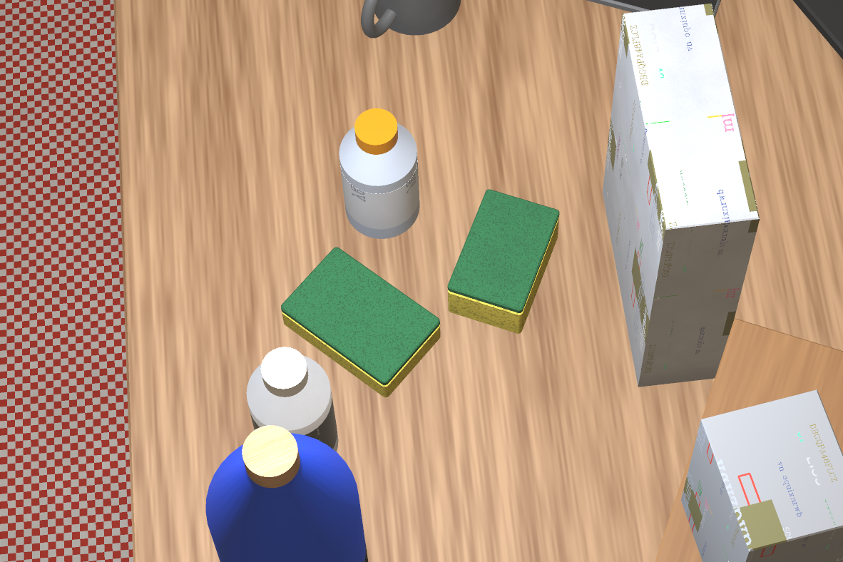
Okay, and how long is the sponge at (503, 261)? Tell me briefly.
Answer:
Approximately 0.3 ft.
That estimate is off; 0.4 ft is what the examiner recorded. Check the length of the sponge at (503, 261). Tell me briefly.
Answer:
According to the information above, 0.4 ft.
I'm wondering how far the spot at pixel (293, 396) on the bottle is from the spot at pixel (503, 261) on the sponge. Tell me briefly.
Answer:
It comes to 0.9 ft.
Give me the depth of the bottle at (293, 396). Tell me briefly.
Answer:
The camera is 5.7 ft from the bottle at (293, 396).
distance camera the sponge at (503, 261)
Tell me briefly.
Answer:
That's 6.2 ft.
